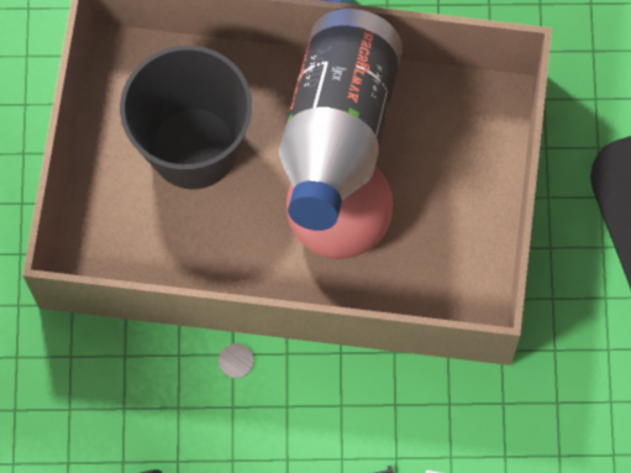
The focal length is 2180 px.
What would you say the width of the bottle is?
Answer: About 0.06 m
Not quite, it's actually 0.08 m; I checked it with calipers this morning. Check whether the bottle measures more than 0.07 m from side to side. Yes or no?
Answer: Yes
